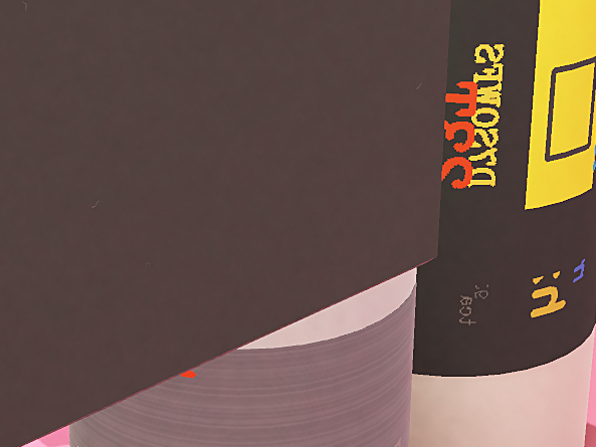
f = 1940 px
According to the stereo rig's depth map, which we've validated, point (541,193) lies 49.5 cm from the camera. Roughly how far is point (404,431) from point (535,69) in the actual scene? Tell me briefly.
Straight line: 13.6 cm.

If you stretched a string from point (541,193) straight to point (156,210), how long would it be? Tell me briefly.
Straight line: 24.7 cm.

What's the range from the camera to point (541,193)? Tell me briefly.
49.5 cm.

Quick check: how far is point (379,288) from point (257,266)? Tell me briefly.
7.2 cm

